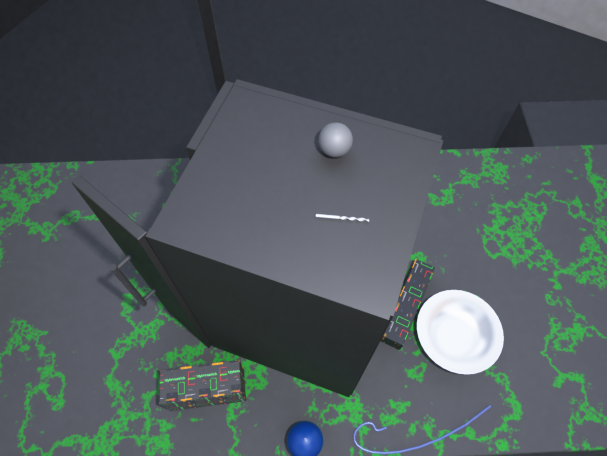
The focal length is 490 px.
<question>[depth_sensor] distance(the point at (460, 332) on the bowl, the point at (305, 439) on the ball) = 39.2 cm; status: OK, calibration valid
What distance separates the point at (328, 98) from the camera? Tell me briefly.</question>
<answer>256.6 cm.</answer>
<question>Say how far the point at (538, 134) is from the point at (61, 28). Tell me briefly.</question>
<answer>261.5 cm</answer>
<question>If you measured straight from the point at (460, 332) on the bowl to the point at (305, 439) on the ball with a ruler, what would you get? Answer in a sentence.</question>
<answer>It's 39.2 cm, as stated.</answer>
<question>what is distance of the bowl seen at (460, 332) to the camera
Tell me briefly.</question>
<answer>101.4 cm.</answer>
